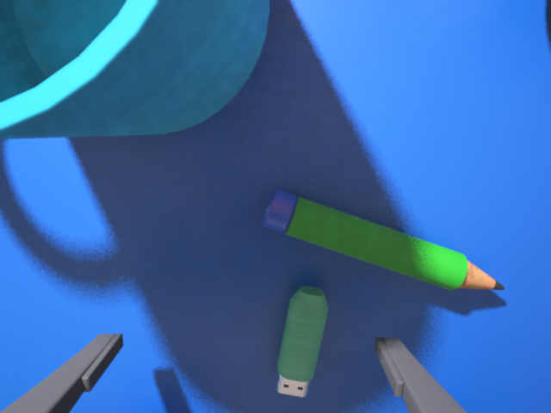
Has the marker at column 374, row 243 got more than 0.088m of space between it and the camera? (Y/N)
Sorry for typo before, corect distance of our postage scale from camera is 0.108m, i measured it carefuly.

Y

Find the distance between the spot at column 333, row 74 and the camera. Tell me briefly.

Roughly 0.127m.

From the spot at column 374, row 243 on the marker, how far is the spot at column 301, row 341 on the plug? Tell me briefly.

Somewhere around 0.048m.

